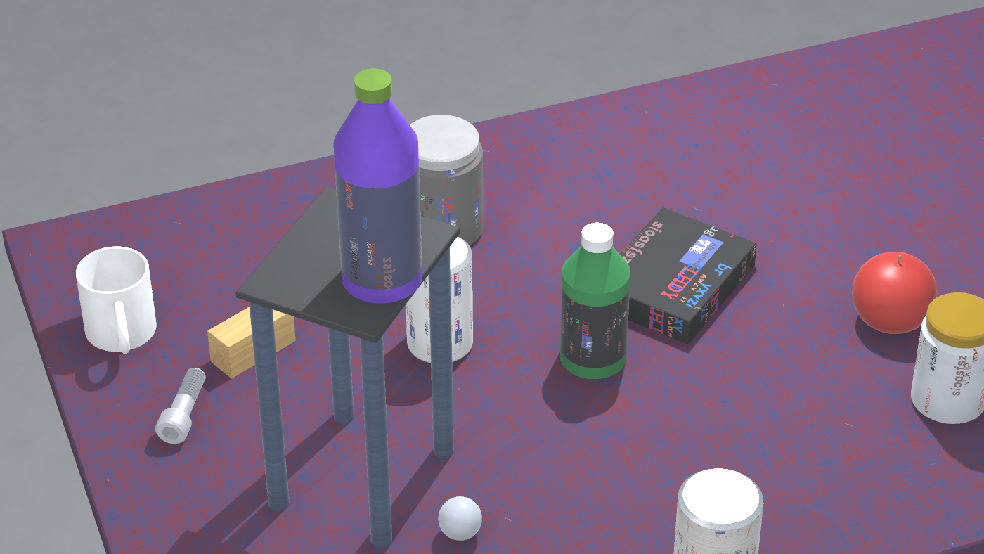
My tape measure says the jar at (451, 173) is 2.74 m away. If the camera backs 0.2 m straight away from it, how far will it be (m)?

2.94 m

